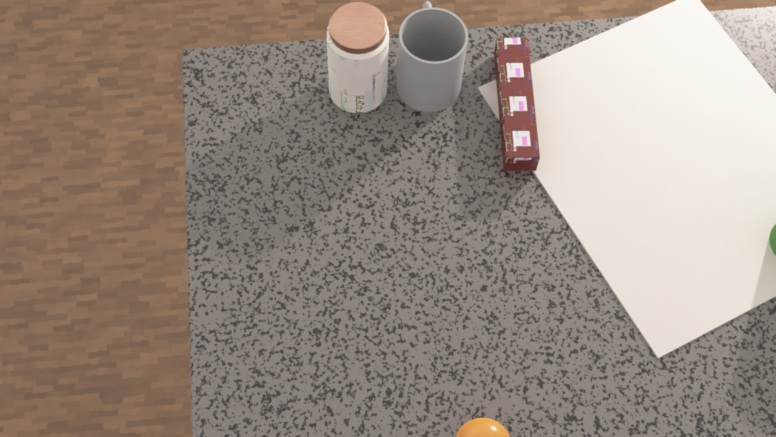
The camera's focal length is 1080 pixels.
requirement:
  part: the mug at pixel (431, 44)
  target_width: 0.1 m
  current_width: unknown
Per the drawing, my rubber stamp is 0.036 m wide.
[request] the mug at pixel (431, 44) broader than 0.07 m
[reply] Yes.
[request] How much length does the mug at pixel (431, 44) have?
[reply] The span of the mug at pixel (431, 44) along its longest direction is 0.14 m.
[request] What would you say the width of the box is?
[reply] Measured across, the box comes to 0.05 m.
